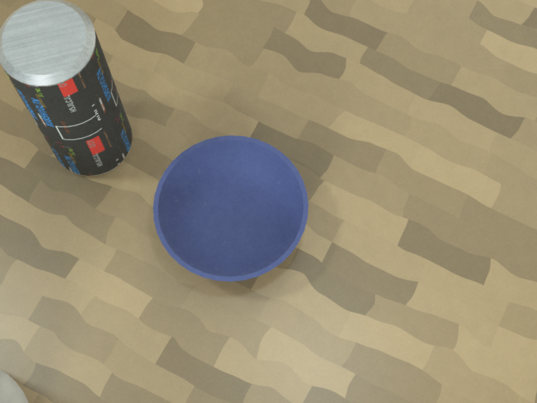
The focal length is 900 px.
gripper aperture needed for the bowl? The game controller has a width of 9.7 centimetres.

9.5 centimetres, roughly.

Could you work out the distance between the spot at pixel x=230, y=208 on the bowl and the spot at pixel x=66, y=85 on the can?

The distance is about 14.8 centimetres.

